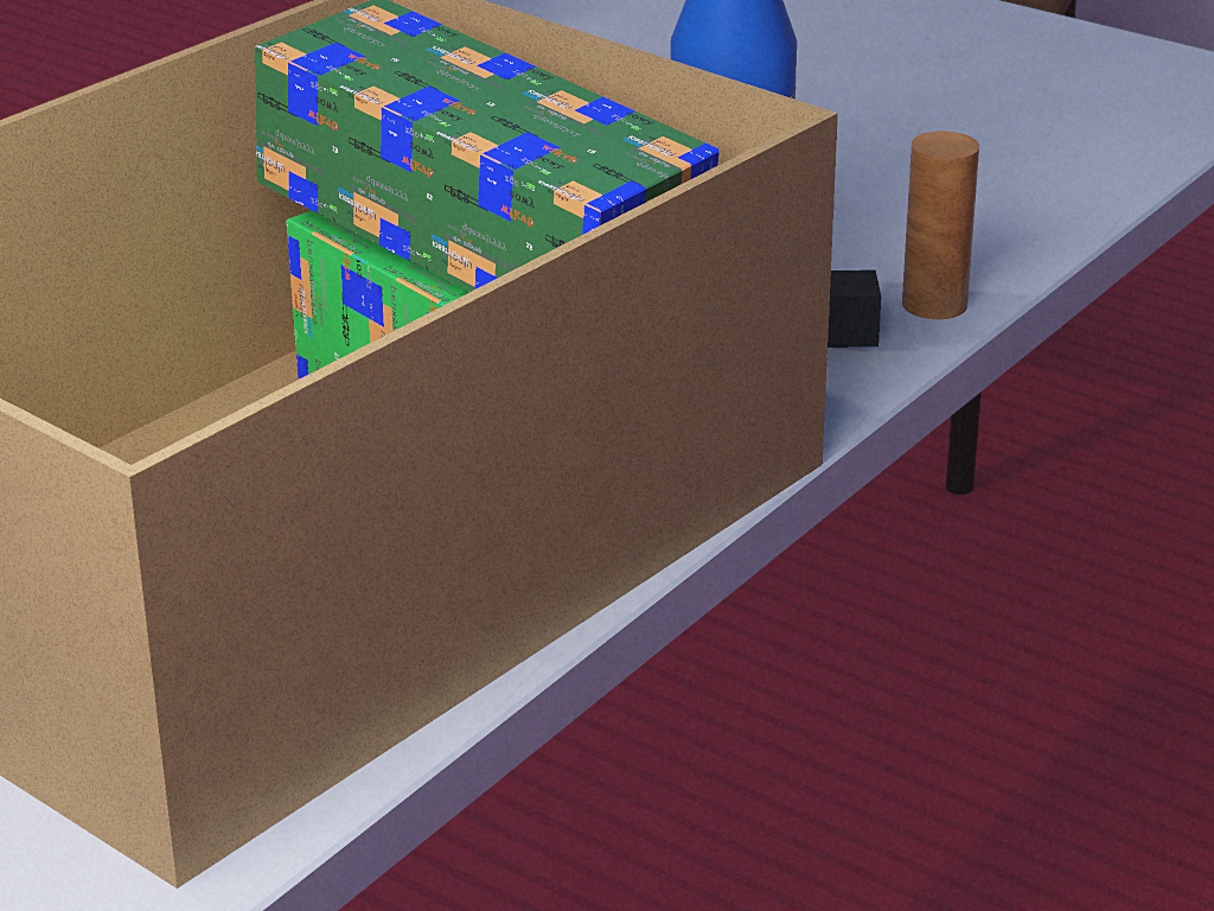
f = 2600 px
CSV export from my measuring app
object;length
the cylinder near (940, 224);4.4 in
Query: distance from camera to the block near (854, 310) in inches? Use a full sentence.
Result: The block near (854, 310) sits 59.6 in from the camera.
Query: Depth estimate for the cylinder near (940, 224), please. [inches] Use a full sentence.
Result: Measured from the camera, the cylinder near (940, 224) is 59.9 in away.
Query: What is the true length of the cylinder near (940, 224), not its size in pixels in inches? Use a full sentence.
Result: The longest visible dimension of the cylinder near (940, 224) is 4.4 in.
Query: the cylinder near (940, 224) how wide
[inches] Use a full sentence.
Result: The cylinder near (940, 224) measures 1.5 in across.
